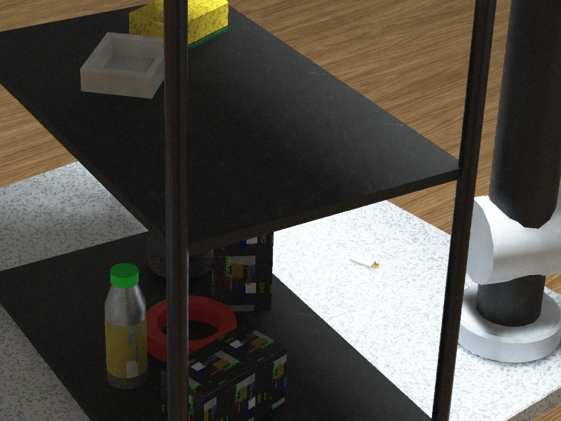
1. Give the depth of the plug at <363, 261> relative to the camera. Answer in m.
1.82m
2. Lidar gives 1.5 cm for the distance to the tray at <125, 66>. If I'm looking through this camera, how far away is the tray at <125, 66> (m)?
I think there's been a mix-up: it looks like 1.54m, not 1.5 cm.
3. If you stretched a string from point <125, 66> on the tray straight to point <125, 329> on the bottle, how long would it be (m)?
0.28m
